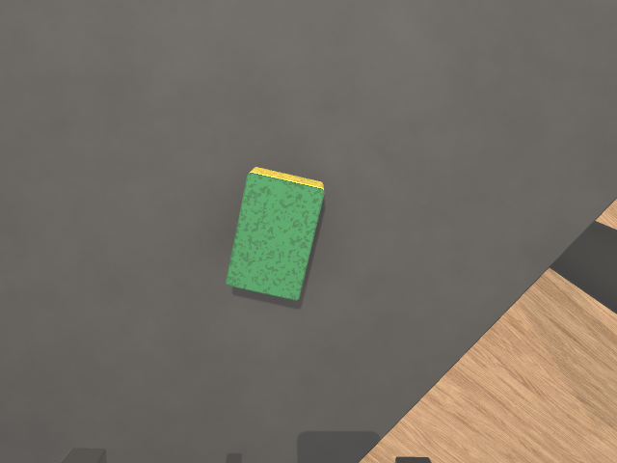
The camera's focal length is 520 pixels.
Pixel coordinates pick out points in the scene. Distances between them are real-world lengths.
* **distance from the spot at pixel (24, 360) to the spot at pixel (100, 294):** 92 mm
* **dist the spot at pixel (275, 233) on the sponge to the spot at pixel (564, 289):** 1174 mm
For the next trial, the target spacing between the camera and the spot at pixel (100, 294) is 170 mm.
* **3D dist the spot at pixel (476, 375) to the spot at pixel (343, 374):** 1059 mm
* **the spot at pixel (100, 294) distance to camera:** 425 mm
